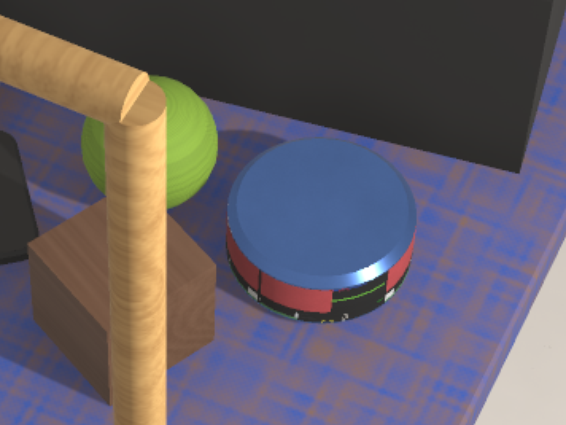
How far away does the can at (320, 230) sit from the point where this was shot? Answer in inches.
41.5 inches.

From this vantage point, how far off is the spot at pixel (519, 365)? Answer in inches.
70.3 inches.

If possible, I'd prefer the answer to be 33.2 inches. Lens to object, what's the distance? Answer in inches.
70.3 inches.

